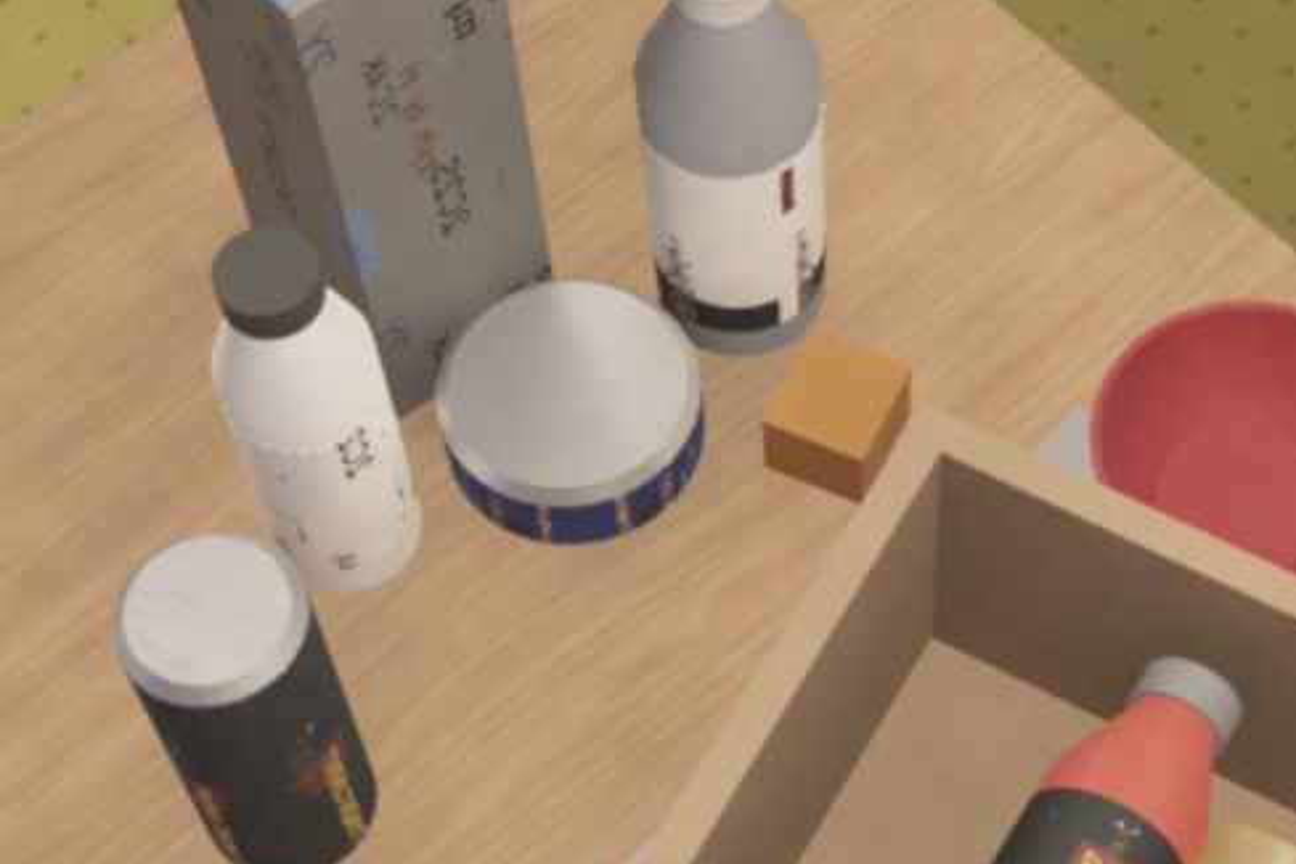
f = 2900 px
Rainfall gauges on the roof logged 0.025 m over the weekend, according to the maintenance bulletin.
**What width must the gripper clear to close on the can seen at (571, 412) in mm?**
approximately 83 millimeters

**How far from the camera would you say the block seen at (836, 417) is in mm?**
approximately 926 millimeters

